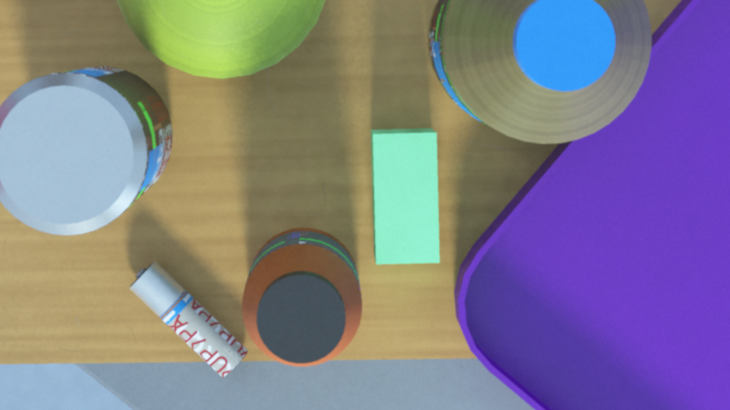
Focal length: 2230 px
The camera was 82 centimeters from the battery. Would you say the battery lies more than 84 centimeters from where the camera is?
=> nope
